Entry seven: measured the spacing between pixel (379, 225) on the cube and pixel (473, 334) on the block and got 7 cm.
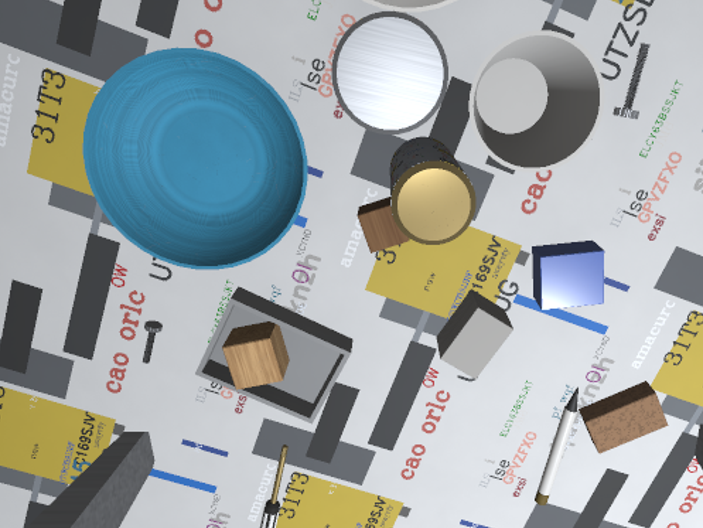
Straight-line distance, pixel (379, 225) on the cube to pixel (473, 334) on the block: 7 cm.
